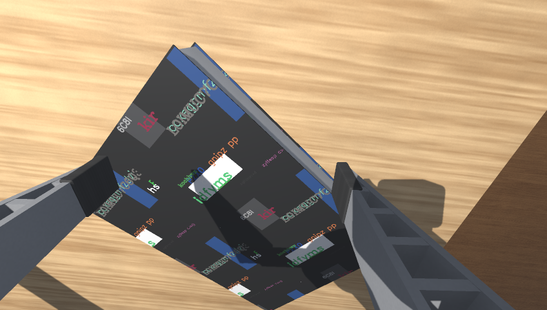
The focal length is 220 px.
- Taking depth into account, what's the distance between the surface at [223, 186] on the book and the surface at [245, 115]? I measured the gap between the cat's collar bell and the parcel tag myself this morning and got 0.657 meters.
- About 0.056 meters
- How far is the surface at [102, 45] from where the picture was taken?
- About 0.145 meters
